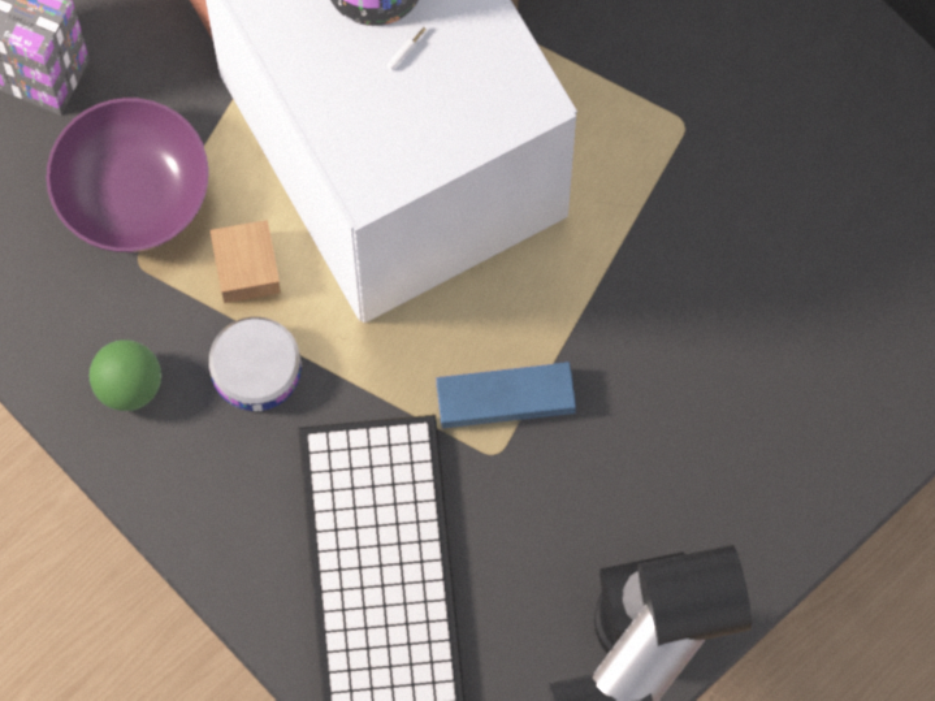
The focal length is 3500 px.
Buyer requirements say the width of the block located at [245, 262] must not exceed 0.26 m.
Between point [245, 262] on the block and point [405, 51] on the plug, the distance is 0.31 m.
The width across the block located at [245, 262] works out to 0.05 m.
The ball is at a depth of 3.24 m.
